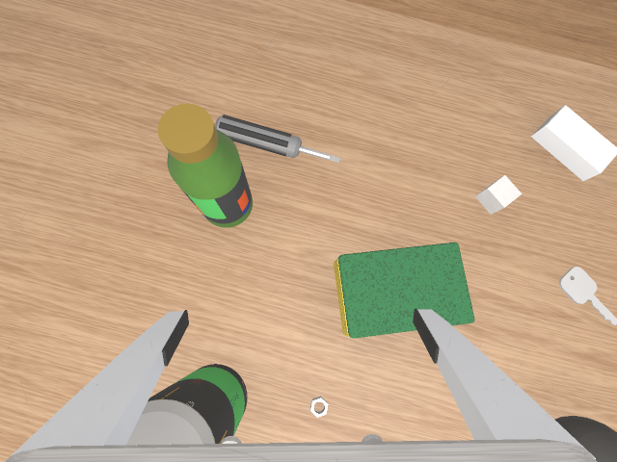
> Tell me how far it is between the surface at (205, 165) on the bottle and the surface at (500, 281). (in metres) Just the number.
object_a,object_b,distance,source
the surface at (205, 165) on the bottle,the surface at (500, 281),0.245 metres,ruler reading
0.245
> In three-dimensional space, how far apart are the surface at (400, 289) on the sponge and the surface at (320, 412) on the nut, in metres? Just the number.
0.106
